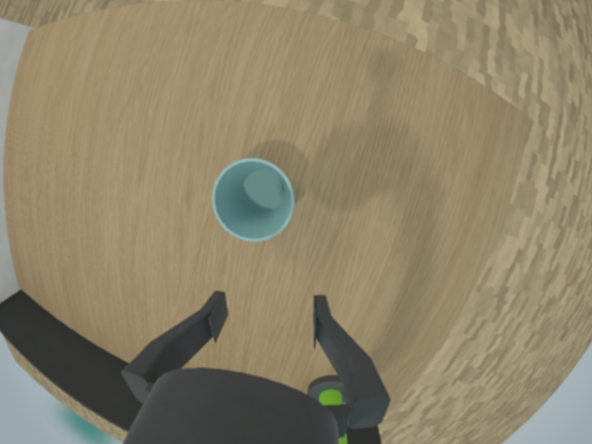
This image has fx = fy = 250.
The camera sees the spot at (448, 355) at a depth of 1.358 m.
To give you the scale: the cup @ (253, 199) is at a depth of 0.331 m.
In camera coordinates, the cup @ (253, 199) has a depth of 0.331 m.
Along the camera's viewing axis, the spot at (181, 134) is 0.315 m out.
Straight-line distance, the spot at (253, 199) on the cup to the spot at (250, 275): 0.114 m.
